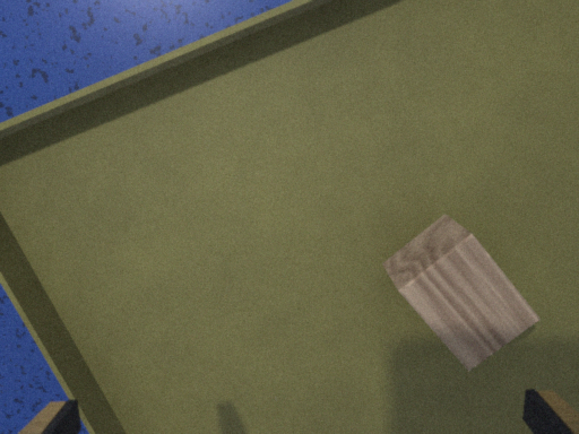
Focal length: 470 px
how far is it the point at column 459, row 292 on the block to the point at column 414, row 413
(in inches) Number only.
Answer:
3
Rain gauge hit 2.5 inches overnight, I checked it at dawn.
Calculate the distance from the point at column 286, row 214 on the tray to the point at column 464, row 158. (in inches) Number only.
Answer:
2.8
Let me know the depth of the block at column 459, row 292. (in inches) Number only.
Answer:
6.4
